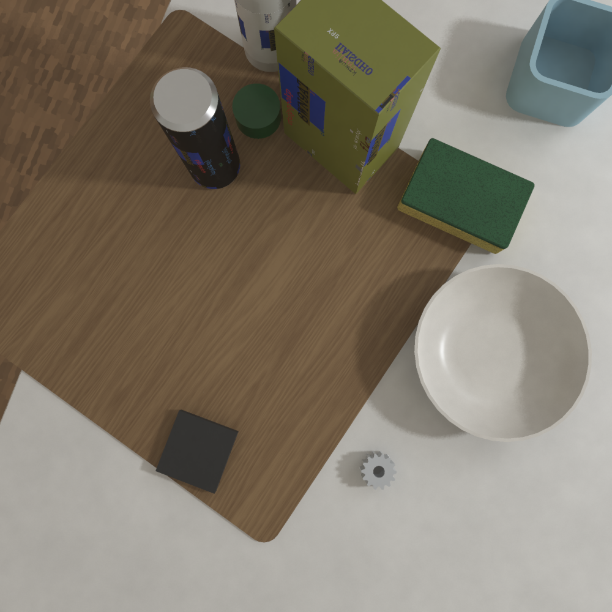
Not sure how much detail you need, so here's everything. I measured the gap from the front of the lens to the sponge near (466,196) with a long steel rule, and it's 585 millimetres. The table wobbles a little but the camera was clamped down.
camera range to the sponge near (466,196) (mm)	585
